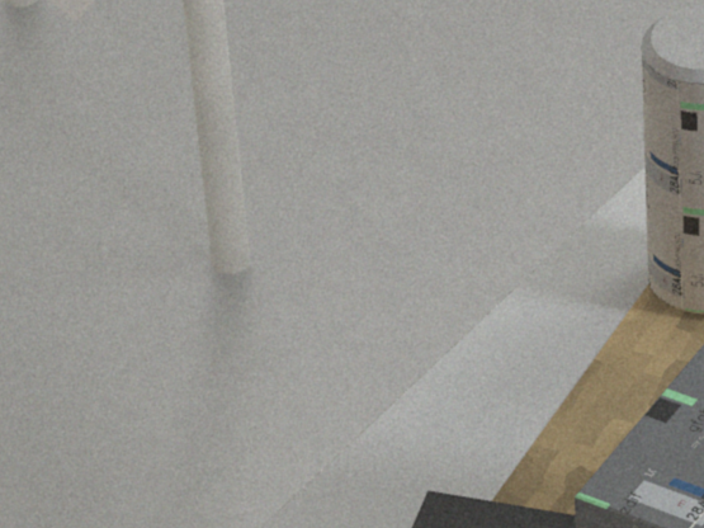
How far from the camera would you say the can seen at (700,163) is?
1.9 meters
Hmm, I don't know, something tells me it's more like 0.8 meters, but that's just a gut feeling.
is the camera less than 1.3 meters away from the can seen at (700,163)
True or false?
false
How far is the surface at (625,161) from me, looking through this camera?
3.3 meters
